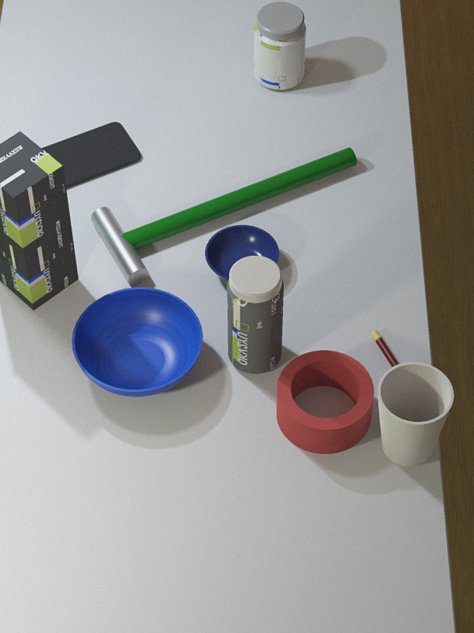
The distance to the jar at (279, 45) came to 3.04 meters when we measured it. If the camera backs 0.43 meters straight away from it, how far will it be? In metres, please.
3.47 meters
